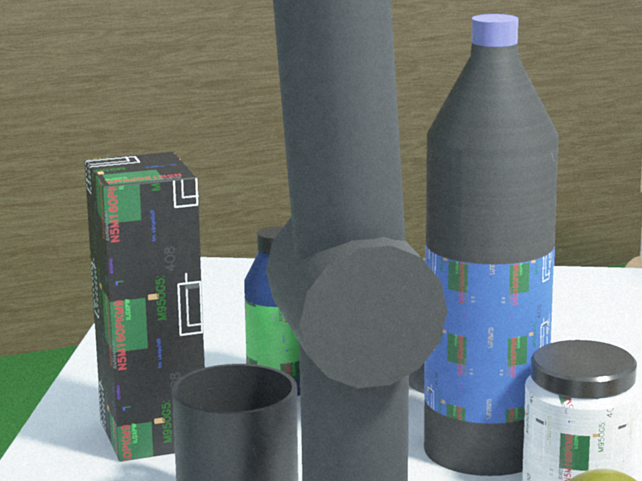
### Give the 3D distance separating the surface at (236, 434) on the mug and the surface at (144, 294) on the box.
About 15.8 centimetres.

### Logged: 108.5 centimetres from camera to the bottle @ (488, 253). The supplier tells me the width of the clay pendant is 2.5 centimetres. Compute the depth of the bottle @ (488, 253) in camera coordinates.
108.5 centimetres.

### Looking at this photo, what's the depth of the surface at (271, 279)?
About 92.7 centimetres.

